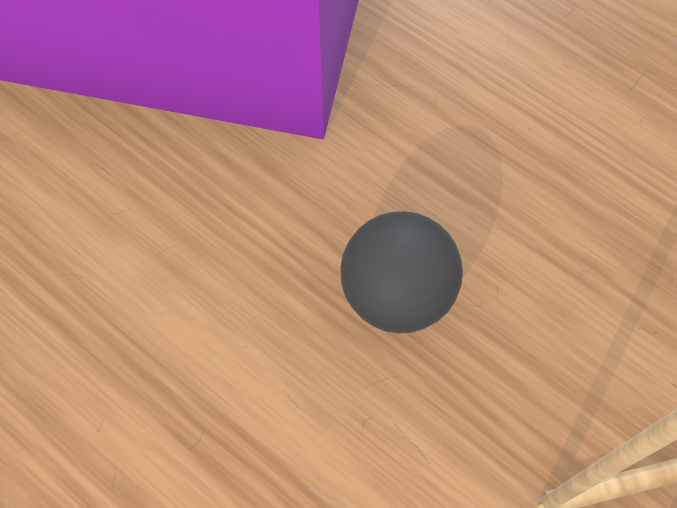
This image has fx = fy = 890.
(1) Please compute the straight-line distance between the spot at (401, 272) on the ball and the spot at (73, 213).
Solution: 12.7 centimetres
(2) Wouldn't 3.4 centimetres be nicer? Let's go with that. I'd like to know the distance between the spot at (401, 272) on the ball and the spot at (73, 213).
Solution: 12.7 centimetres
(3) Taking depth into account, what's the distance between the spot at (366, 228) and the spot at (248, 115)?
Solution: 7.5 centimetres
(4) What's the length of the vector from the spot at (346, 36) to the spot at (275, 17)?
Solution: 7.5 centimetres
